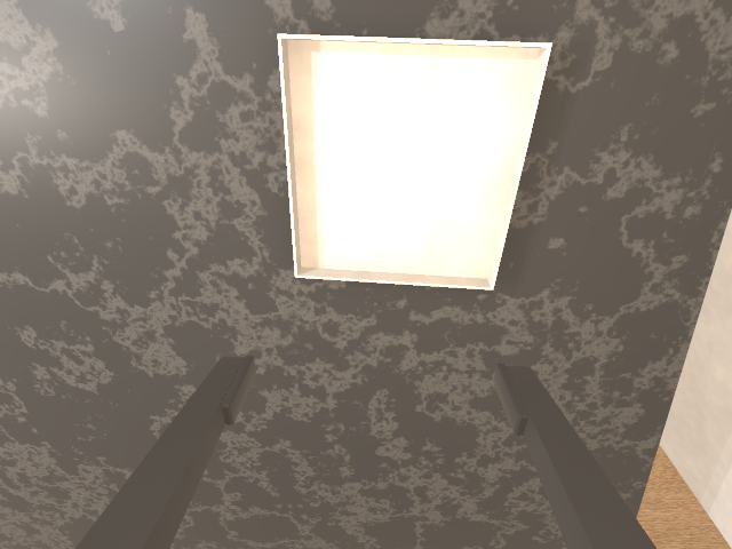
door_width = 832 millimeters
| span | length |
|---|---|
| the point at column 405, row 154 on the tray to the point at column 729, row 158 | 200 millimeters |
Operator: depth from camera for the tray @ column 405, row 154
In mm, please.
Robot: 240 millimeters
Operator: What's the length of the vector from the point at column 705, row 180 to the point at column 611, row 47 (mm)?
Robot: 109 millimeters
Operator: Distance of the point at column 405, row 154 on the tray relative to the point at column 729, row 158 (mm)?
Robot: 200 millimeters
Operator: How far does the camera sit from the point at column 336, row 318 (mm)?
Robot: 312 millimeters
